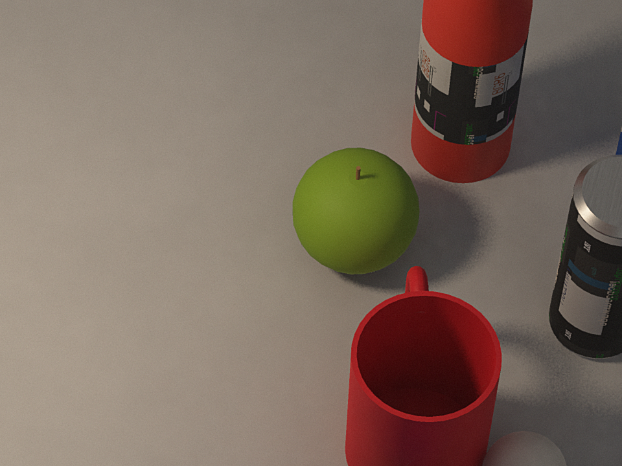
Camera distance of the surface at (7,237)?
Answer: 4.4ft.
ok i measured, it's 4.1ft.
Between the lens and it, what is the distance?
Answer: 4.1ft.
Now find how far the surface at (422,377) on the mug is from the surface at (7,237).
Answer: 0.8ft.
